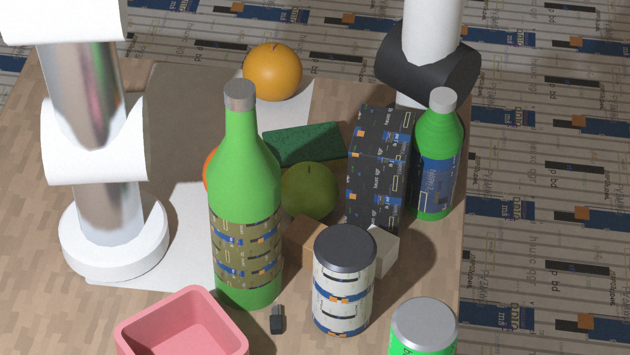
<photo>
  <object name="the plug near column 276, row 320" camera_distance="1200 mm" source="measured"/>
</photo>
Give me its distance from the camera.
1200 mm
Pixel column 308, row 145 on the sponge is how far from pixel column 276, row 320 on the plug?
253 mm
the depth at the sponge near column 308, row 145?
1360 mm
